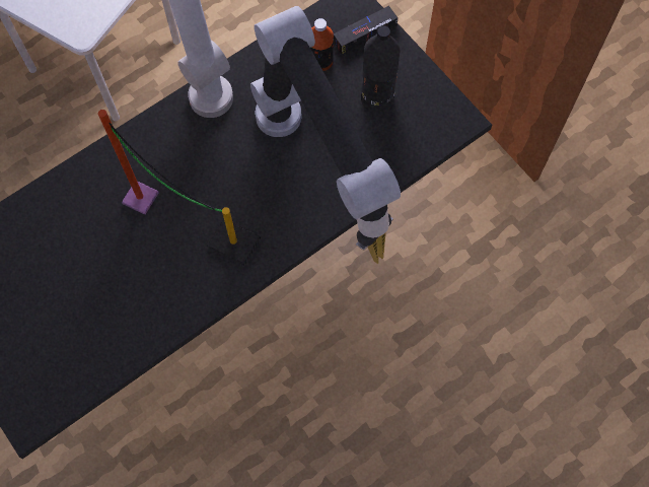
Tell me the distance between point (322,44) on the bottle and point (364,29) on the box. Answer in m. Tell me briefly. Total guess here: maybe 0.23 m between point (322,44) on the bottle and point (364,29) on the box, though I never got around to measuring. Straight line: 0.18 m.
